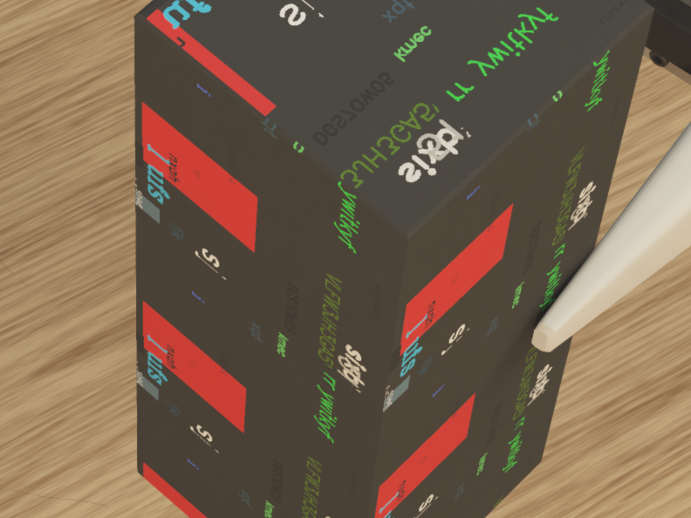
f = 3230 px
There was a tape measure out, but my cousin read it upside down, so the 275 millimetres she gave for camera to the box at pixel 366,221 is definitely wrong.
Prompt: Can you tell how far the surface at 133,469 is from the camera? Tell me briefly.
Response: The scene depth at the surface at 133,469 is 1046 millimetres.

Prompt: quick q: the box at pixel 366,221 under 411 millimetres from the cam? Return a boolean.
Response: False

